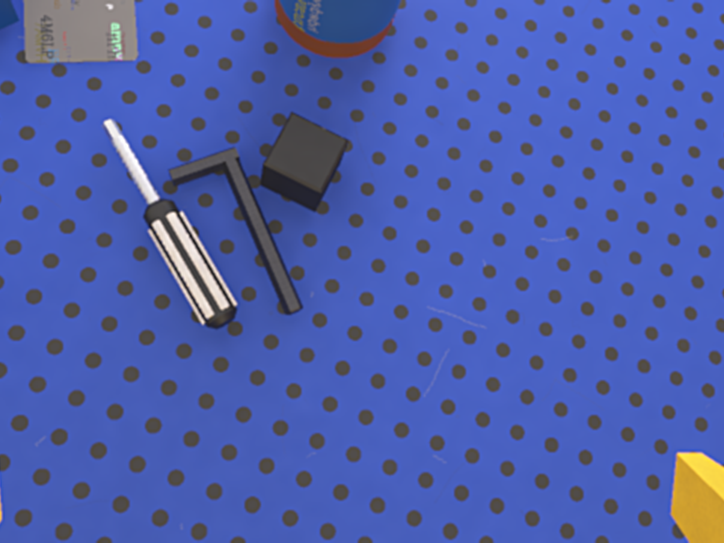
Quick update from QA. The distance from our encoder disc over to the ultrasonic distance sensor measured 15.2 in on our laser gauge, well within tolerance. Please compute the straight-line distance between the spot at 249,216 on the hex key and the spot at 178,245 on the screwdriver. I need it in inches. It comes to 1.5 in.
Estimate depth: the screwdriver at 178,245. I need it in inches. 15.3 in or so.
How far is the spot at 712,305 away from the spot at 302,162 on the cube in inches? My estimate is 9.1 in.
